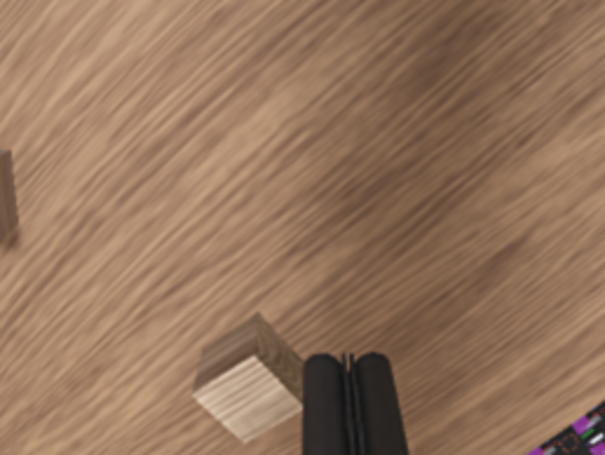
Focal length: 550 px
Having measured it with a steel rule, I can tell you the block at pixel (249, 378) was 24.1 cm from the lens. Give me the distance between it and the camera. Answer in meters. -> It's 0.241 m away.
